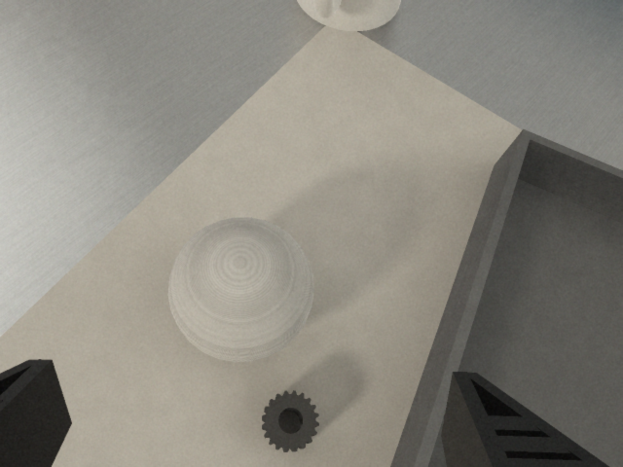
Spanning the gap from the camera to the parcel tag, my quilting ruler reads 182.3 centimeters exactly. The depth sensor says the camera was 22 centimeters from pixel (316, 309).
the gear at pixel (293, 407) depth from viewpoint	18.6 centimeters
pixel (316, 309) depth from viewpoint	22 centimeters
